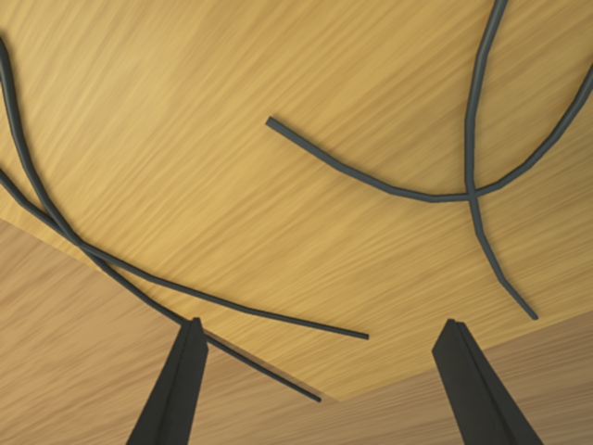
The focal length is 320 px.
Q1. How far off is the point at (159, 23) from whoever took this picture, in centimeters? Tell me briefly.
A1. It's 12cm away.

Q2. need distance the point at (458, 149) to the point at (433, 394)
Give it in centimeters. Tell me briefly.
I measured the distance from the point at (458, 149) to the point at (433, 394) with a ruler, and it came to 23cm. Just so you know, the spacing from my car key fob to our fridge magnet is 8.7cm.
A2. 23cm

